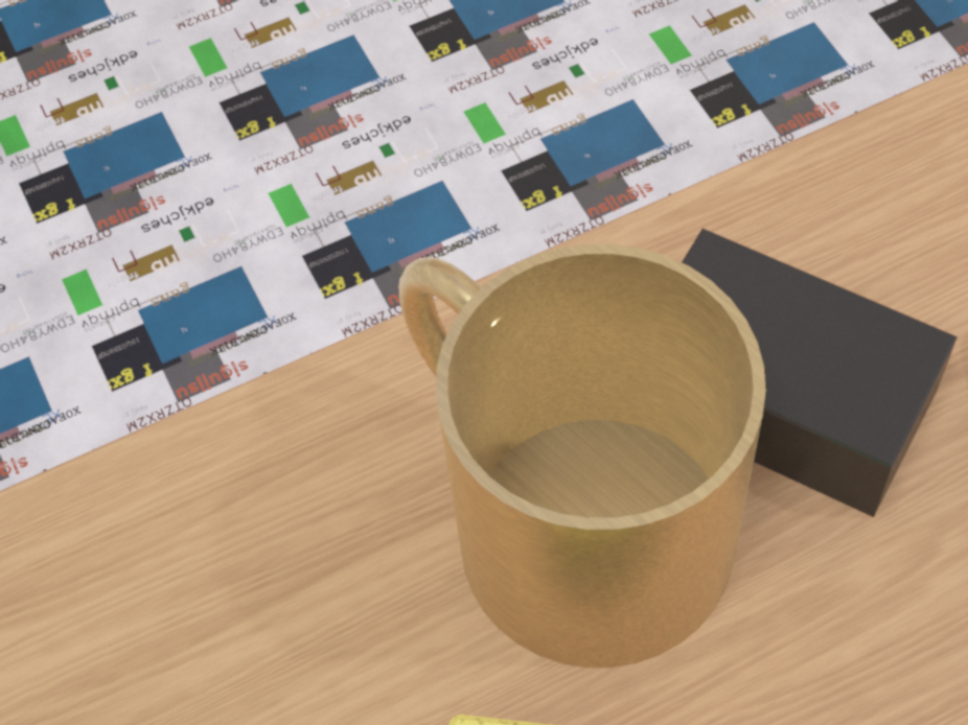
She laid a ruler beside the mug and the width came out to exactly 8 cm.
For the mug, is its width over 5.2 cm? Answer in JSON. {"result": true}
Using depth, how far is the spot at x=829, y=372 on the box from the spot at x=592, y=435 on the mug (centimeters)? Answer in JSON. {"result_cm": 7.4}
